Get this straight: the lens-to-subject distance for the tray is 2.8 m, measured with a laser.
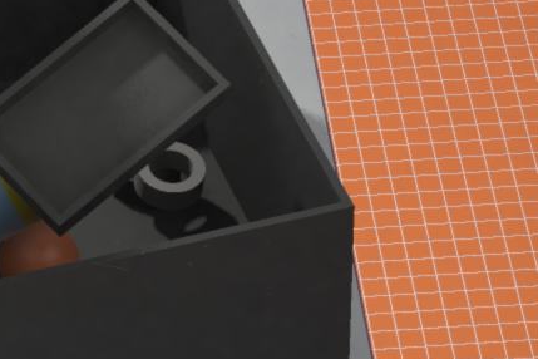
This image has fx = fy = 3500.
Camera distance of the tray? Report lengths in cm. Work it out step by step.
Depth ≈ 280.0 cm (from the question)
There's nothing to calculate: the depth is 280.0 cm.
